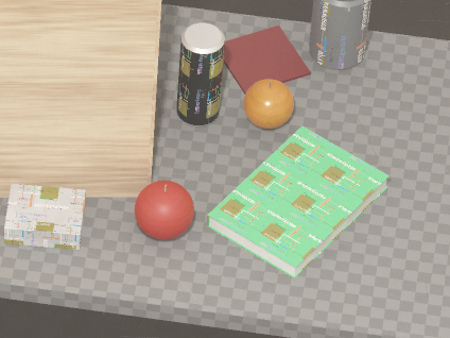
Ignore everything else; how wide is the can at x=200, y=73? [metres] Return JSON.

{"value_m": 0.05}

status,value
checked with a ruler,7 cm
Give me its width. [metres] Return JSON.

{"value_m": 0.07}

